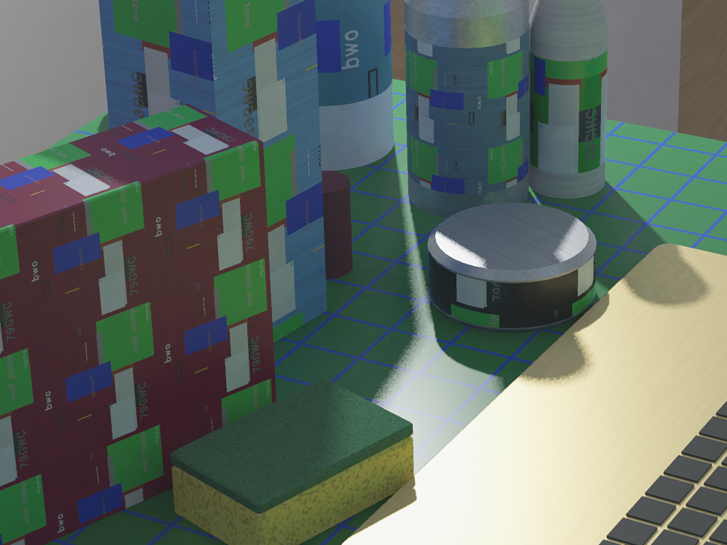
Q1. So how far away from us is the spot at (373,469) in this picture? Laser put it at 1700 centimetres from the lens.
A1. Roughly 103.7 centimetres. The 1700 centimetres figure must have the wrong number or unit.

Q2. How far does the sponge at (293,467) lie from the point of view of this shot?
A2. Roughly 101.7 centimetres

